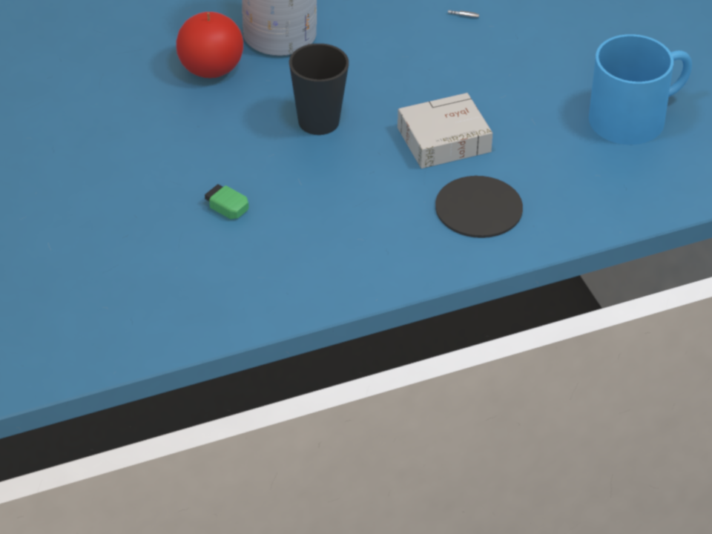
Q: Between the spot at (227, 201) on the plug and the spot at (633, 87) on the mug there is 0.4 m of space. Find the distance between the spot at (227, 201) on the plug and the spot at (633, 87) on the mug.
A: 0.4 m
